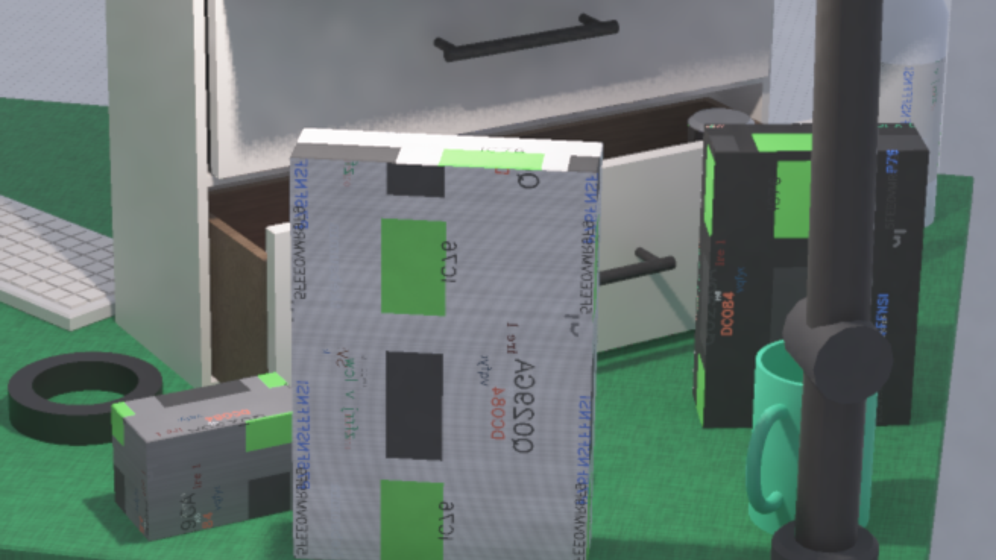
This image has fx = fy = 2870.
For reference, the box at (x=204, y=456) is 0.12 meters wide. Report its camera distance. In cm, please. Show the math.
Real size ≈ 12.0 cm (as stated)
Endpoints: (114, 476), (291, 441)
Size in pixels = √((291 − 114)² + (476 − 441)²) = 180 px
Distance from the camera = focal length × real size / size in pixels = 2870 × 12.0 / 180 = 191.3 cm
